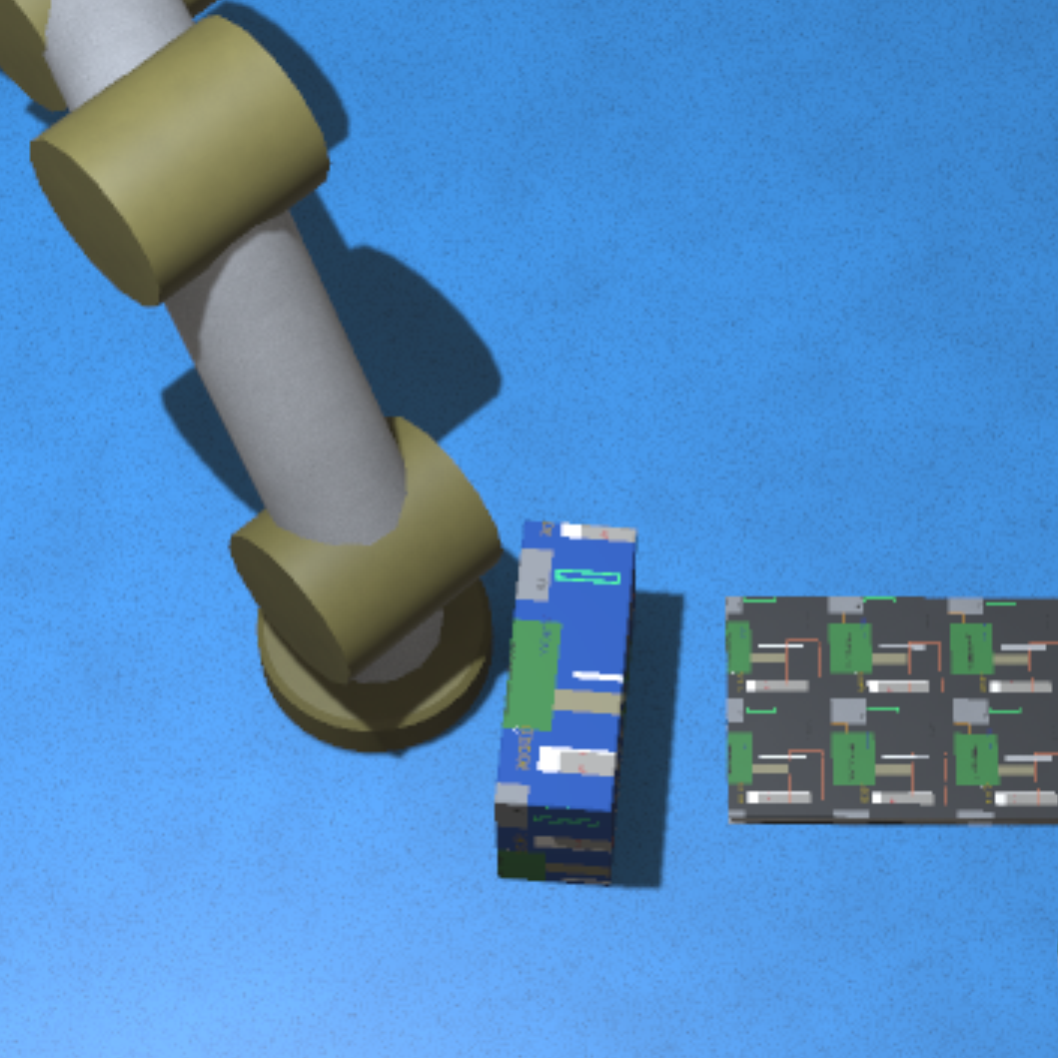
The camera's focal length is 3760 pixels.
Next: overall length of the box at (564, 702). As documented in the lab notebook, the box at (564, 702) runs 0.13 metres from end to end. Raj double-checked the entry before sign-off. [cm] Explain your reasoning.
Real size = 13.0 cm (as stated)
So the length is 13.0 cm.
